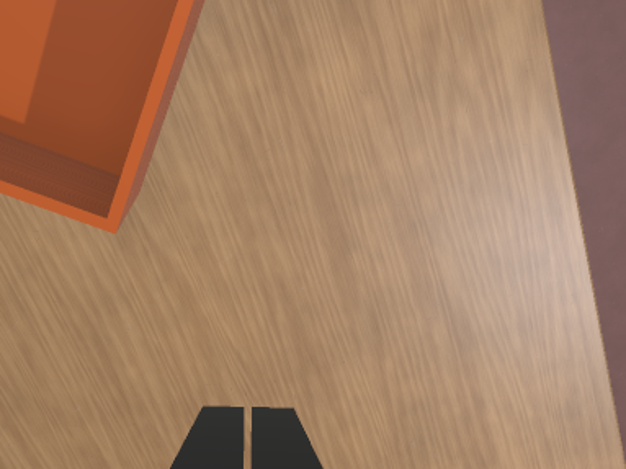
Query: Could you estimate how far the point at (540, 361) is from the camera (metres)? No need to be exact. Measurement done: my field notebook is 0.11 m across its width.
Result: 0.51
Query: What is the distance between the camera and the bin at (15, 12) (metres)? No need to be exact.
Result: 0.39
